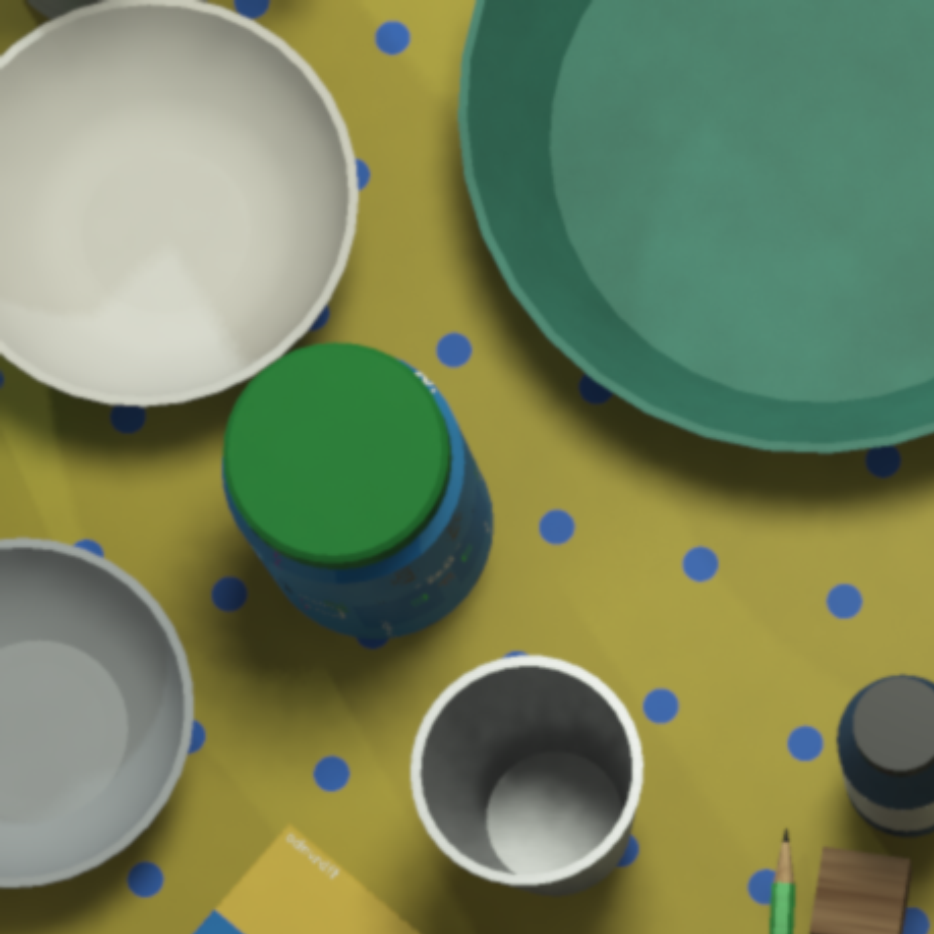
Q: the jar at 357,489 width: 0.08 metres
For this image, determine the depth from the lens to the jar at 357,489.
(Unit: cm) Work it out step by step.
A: True span = 8.0 cm (your figure)
Edges: (251, 543), (462, 437)
Span in pixels = sqrt((462 - 251)**2 + (543 - 437)**2) = 236 px
Focal length ~ 5400 px
Distance = focal length * true span / span in pixels = 5400 * 8.0 / 236 = 183.1 cm
